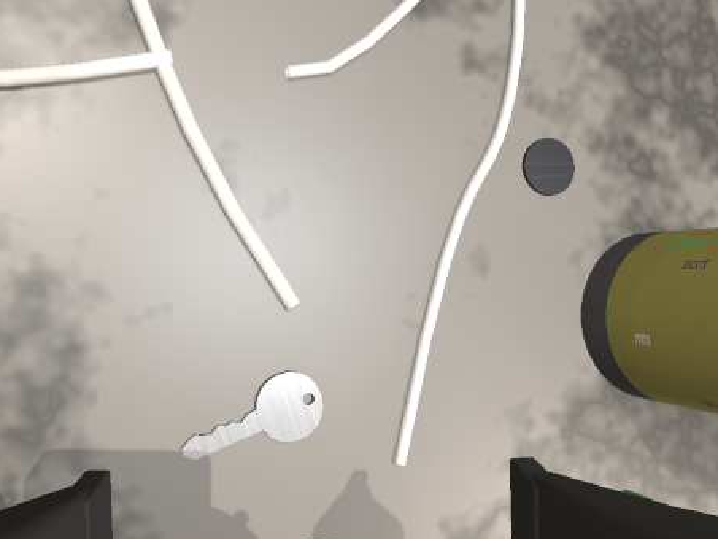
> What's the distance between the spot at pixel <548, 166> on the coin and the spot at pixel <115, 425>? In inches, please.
About 7 inches.
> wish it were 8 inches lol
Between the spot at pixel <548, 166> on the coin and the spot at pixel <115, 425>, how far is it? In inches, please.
About 7 inches, straight-line.
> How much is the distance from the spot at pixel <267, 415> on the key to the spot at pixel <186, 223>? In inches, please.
Roughly 2.7 inches.
